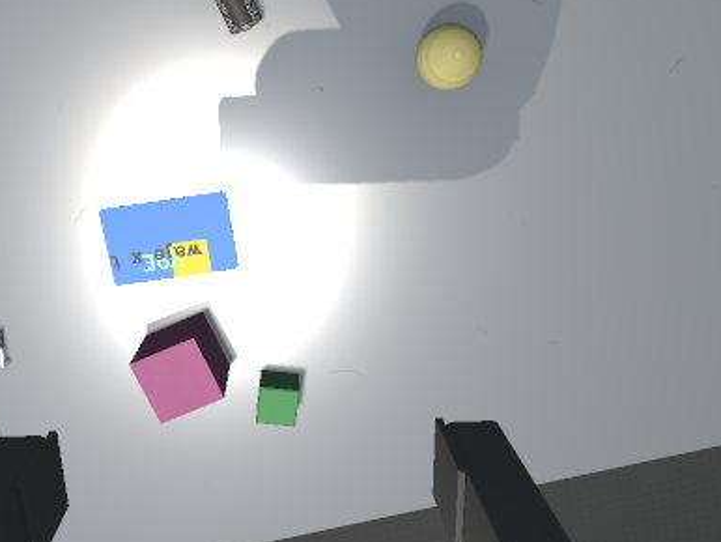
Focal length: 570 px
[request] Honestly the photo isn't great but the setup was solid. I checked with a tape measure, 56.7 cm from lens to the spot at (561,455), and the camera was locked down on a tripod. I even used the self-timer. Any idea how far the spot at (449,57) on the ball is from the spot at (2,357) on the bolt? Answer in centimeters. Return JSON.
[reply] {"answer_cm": 43.4}
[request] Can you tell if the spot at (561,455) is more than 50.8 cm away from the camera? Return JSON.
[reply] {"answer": true}
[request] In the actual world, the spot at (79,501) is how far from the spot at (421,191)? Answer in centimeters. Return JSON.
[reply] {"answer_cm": 41.8}
